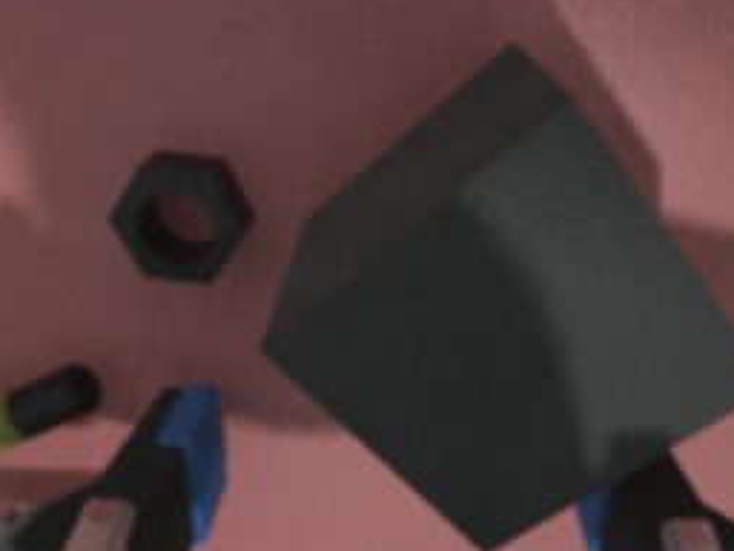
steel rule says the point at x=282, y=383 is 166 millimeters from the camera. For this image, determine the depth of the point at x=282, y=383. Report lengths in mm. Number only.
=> 166
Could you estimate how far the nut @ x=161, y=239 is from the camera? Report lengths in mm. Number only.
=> 146
